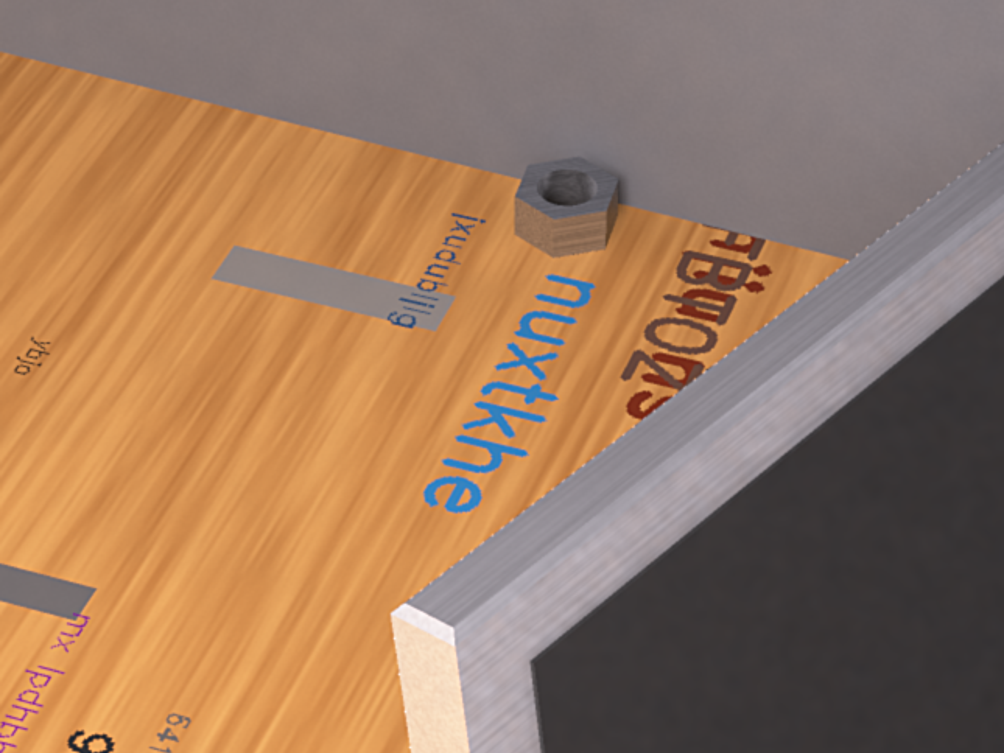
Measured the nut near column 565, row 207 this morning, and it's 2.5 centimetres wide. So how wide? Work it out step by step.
Actual size = 2.5 cm (as stated)
There's nothing to calculate: the width is 2.5 cm.
